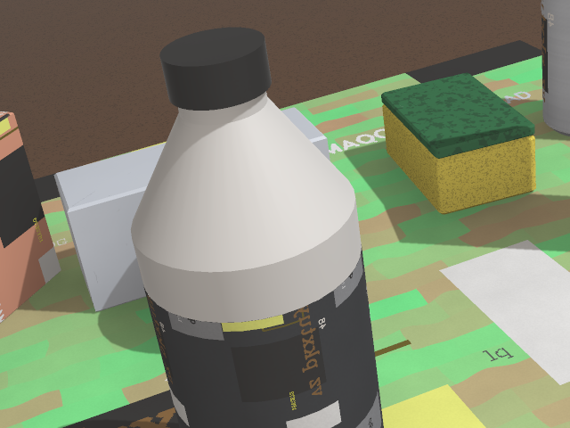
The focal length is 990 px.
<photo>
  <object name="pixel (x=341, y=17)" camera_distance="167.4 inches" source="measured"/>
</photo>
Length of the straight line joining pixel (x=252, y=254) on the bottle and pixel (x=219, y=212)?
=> Roughly 0.8 inches
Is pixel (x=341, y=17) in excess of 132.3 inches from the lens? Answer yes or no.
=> Yes
